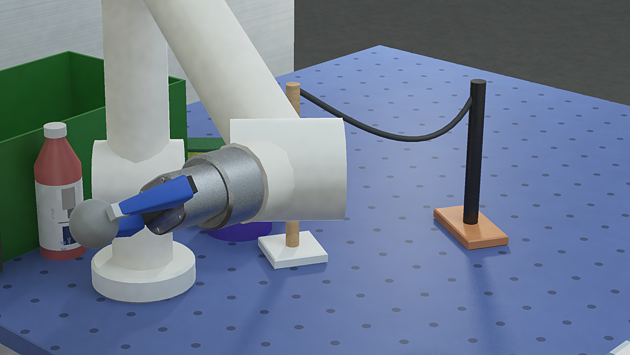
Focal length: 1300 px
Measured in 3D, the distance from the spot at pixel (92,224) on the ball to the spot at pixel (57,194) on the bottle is 667 millimeters.
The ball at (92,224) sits 1107 millimeters from the camera.
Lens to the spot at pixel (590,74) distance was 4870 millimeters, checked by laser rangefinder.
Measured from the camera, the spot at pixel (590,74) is 4870 millimeters away.
